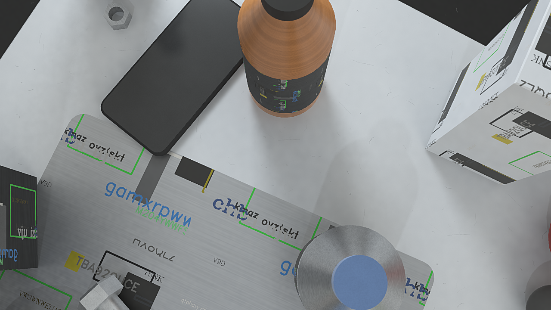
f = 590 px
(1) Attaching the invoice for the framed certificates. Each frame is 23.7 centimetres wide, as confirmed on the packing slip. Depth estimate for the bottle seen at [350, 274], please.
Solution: 32.7 centimetres.
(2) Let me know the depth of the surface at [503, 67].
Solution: 33.7 centimetres.
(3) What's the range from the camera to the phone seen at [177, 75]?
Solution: It's about 48 centimetres away.
